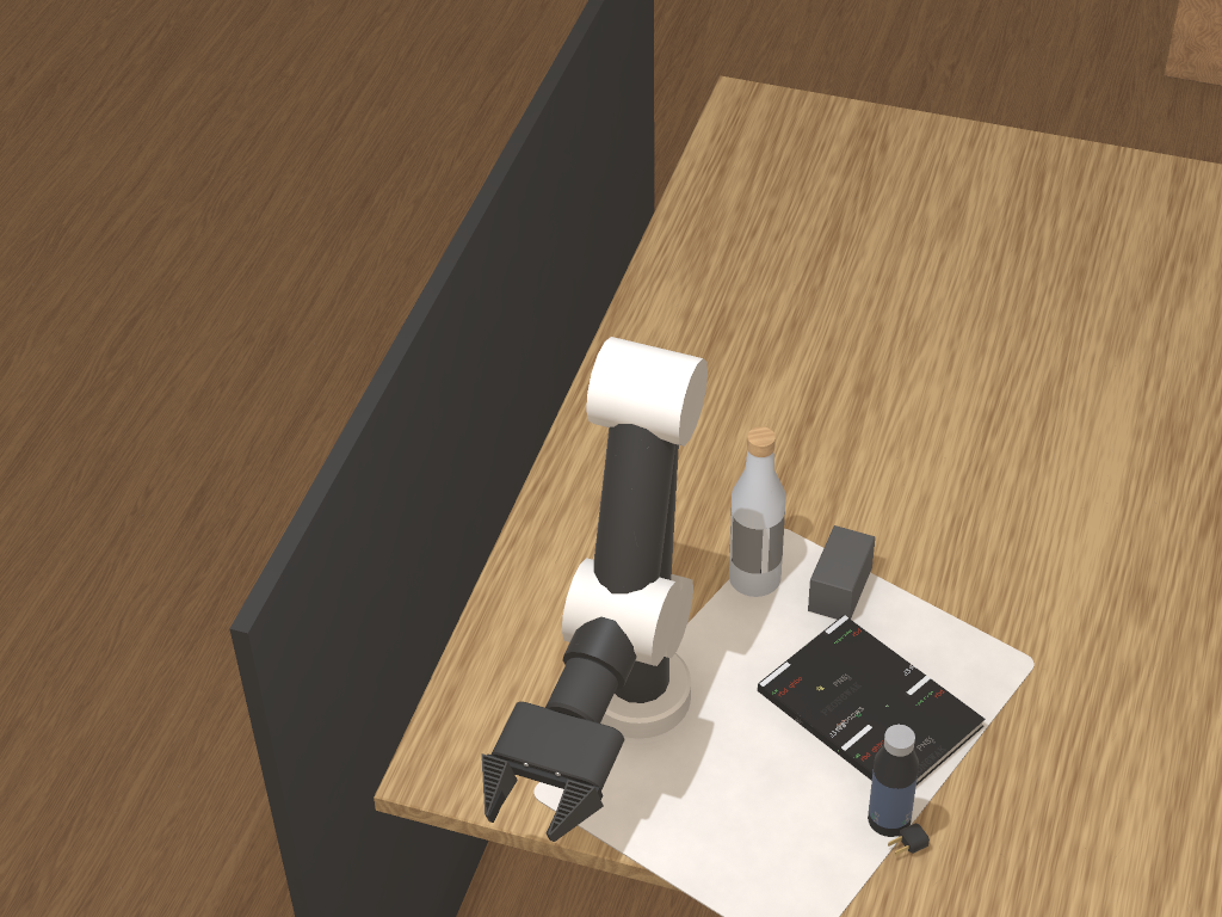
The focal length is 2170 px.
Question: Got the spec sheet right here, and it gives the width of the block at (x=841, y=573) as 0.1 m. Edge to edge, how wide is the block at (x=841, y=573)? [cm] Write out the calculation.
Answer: Actual size ~ 10.0 cm (given)
There's nothing to calculate: the width is 10.0 cm.
